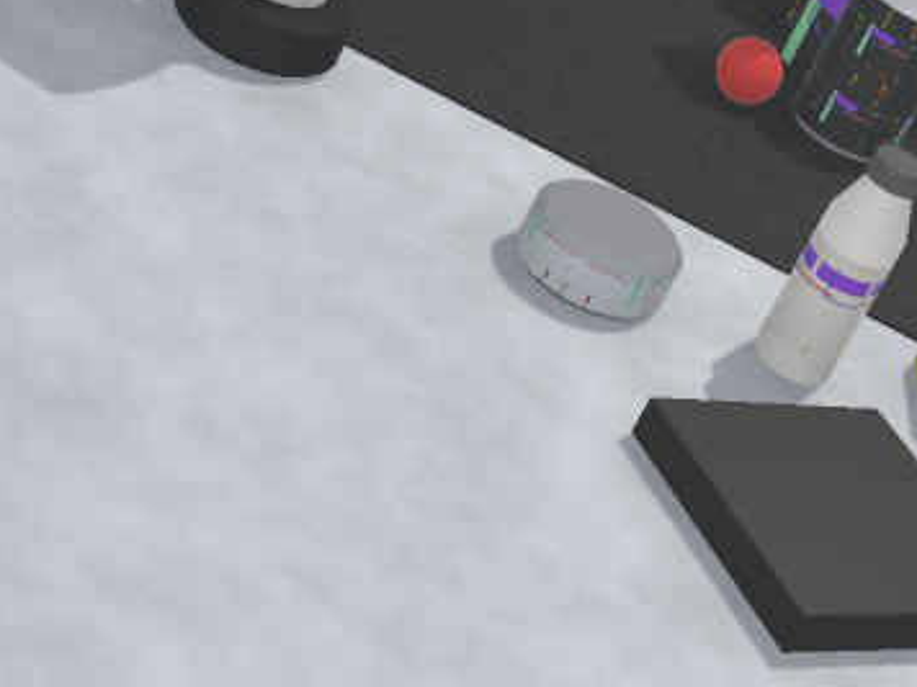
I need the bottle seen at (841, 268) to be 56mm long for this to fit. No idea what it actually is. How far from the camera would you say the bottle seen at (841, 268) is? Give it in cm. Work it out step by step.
Real size ~ 13.7 cm
Edges: (781, 375), (907, 154)
Size in pixels = sqrt((907 - 781)**2 + (375 - 154)**2) = 254 px
Focal length ~ 2540 px
Depth = focal length * real size / size in pixels = 2540 * 13.7 / 254 = 137.0 cm
